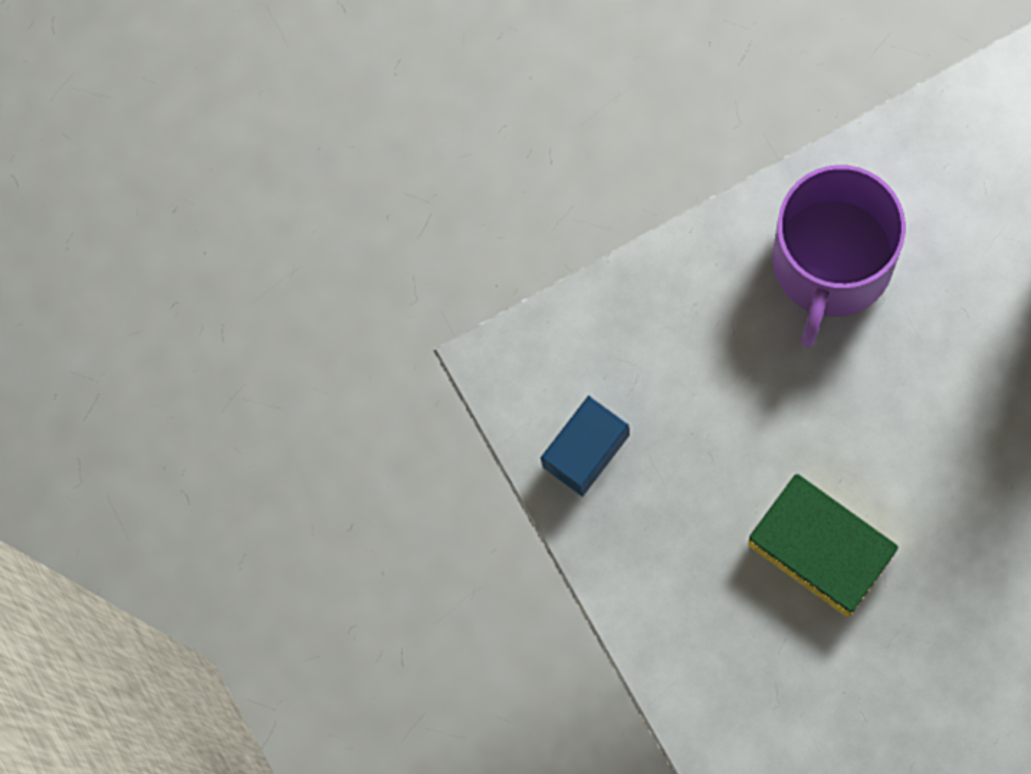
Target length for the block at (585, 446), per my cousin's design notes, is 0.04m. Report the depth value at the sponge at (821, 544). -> 1.62m.
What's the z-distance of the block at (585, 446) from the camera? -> 1.63m.
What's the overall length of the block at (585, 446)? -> 0.06m.
